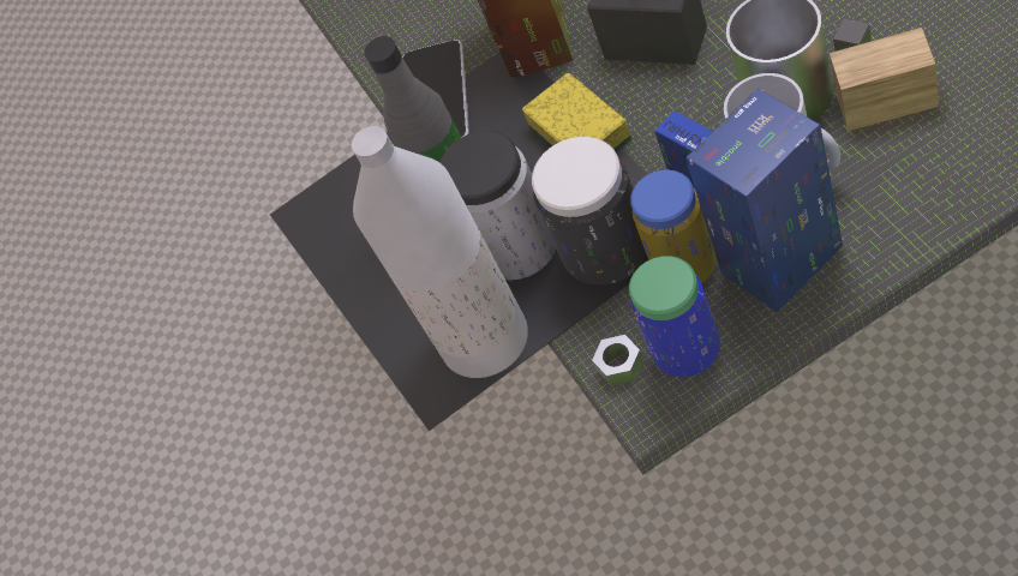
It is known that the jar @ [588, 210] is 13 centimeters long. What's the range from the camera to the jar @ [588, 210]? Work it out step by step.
True size = 13.0 cm (as stated)
Endpoints: (561, 141), (621, 278)
Apparent size = sqrt((621 - 561)^2 + (278 - 141)^2) = 150 px
Focal length: about 1520 px
Depth = focal length * true size / apparent size = 1520 * 13.0 / 150 = 131.7 cm
